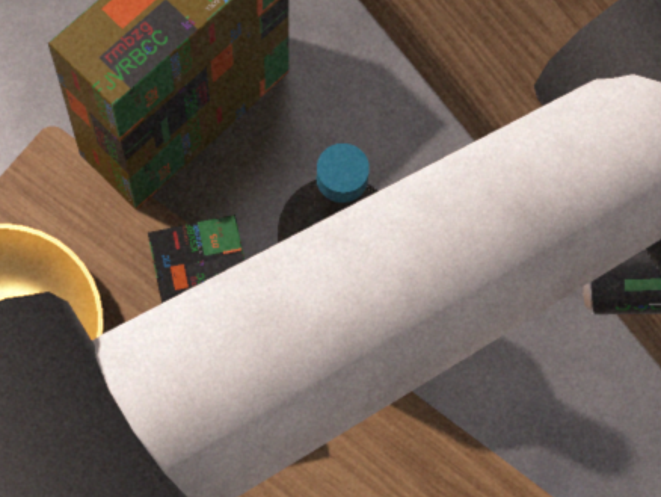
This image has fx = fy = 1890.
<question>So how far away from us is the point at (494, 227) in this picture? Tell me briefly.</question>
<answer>In camera coordinates, the point at (494, 227) has a depth of 0.756 m.</answer>
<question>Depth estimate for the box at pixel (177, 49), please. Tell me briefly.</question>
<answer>Measured from the camera, the box at pixel (177, 49) is 1.212 m away.</answer>
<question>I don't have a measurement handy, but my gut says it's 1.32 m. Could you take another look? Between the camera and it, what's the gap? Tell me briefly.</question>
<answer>The camera is separated from the box at pixel (177, 49) by 1.212 m.</answer>
